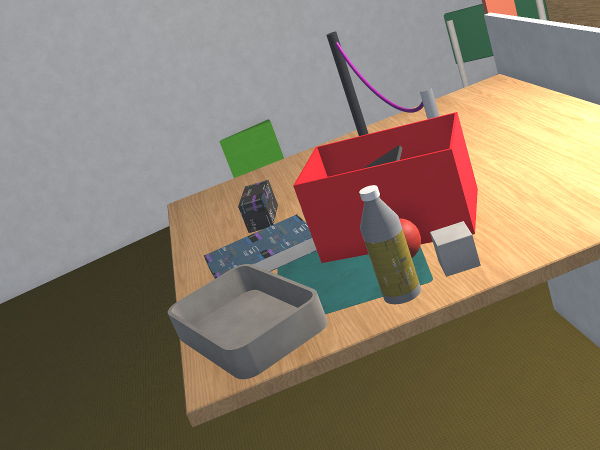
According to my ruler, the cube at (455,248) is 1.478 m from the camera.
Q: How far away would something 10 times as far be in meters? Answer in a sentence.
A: That would be 14.78 m.
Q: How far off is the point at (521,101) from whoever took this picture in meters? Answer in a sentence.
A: The camera is 2.296 m from the point at (521,101).
